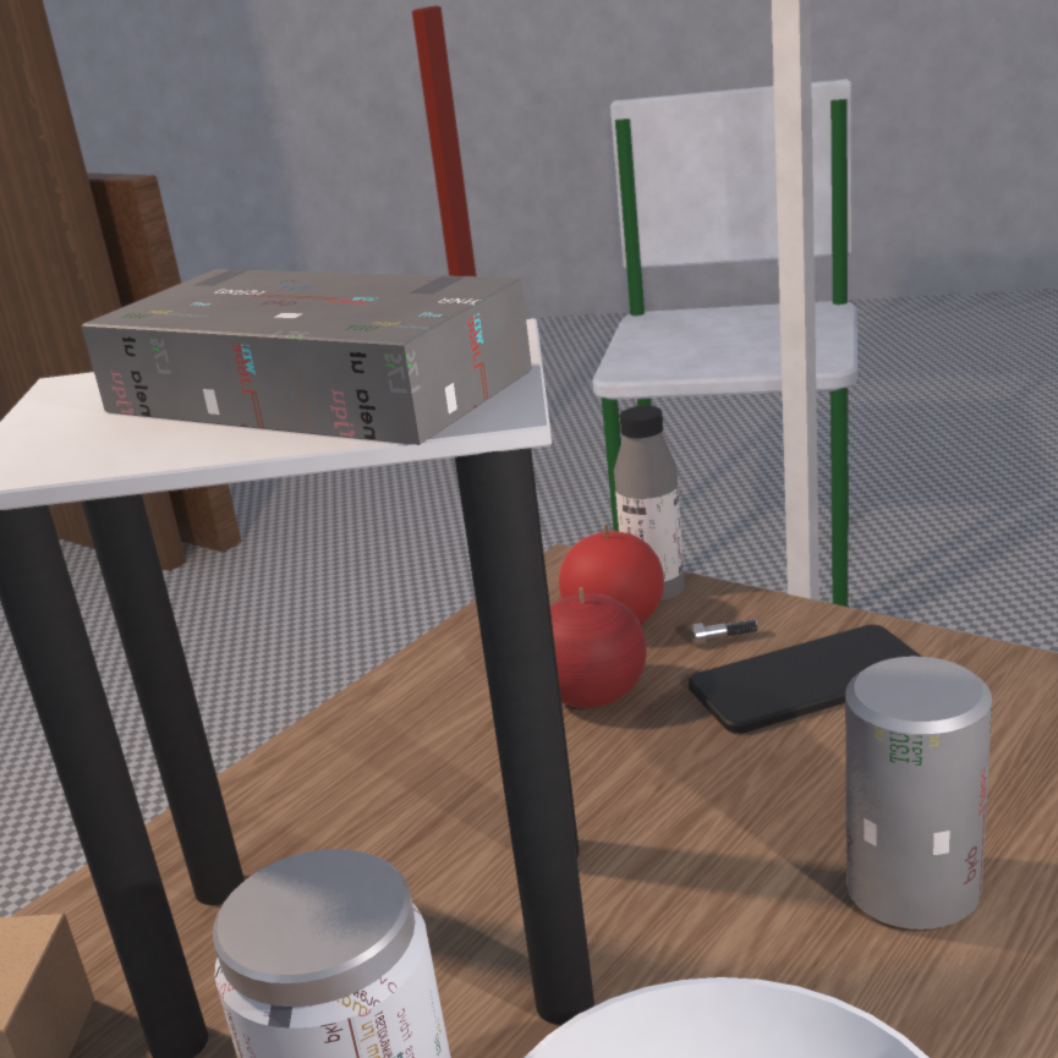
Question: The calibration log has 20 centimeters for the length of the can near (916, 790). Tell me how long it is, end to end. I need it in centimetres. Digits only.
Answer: 20

